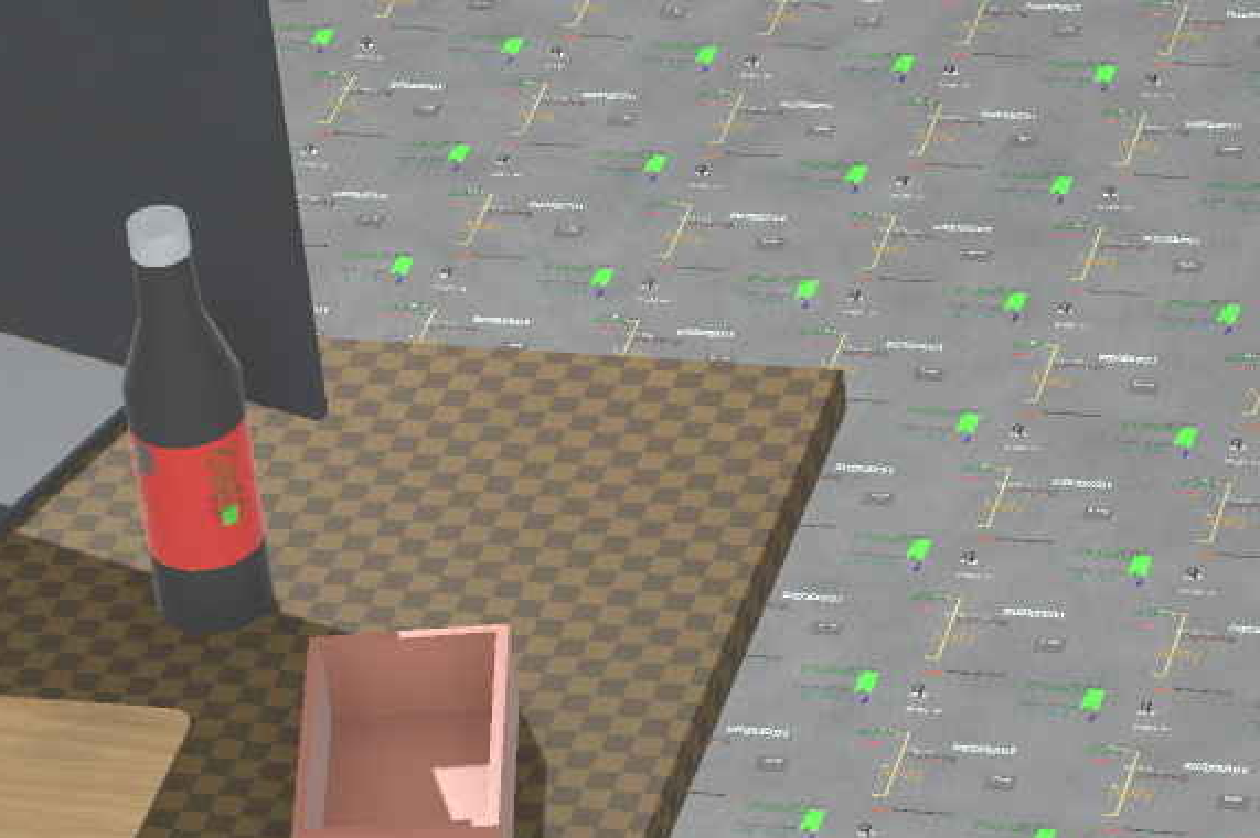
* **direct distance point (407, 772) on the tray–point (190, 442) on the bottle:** 0.2 metres
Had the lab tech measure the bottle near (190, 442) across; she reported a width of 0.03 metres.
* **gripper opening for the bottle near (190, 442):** 0.03 metres
